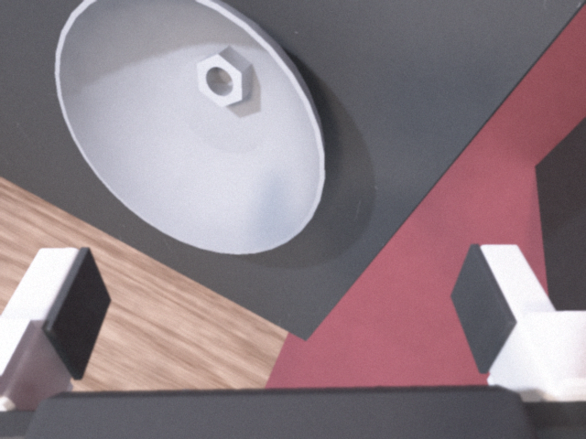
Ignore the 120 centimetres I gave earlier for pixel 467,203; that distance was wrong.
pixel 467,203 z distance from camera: 111.2 centimetres
